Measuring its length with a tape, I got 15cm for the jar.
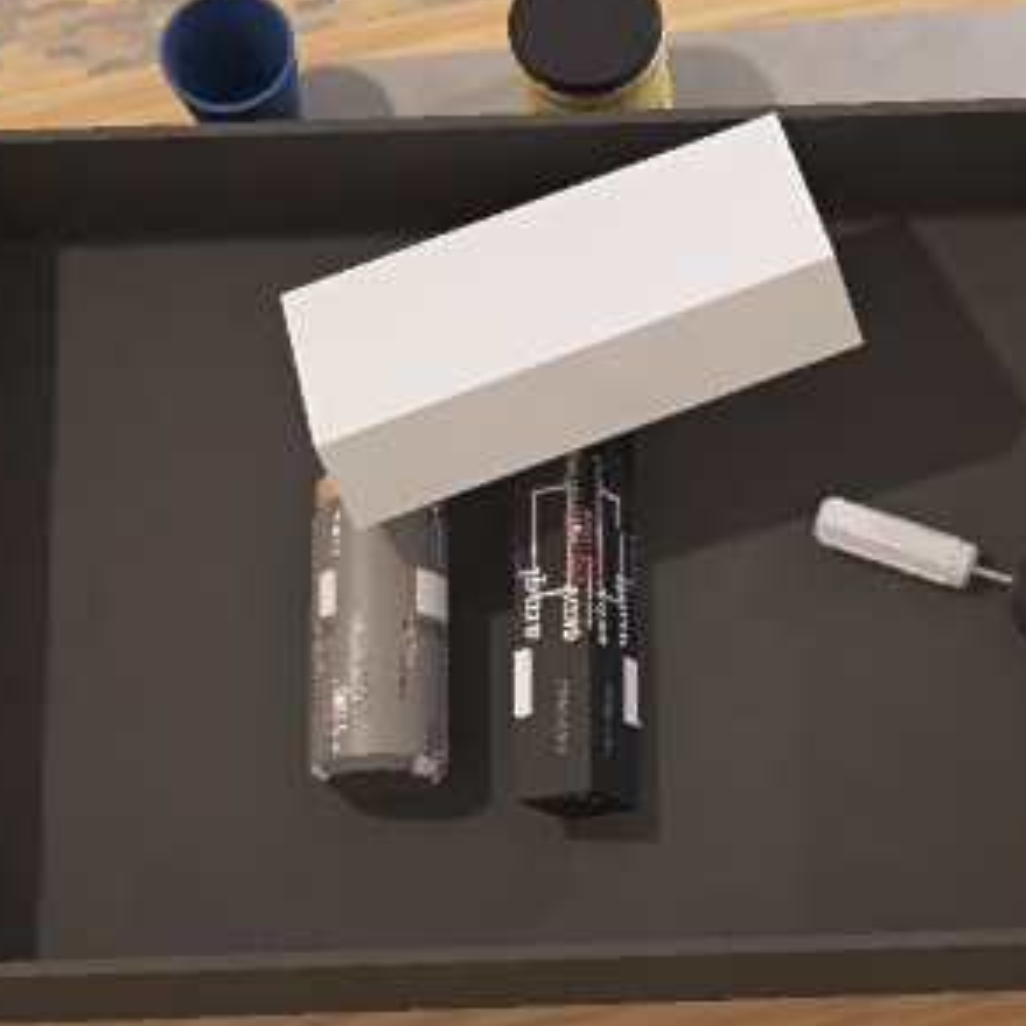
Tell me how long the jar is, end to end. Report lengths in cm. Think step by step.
Actual span = 15.0 cm, as given
Answer: 15.0 cm
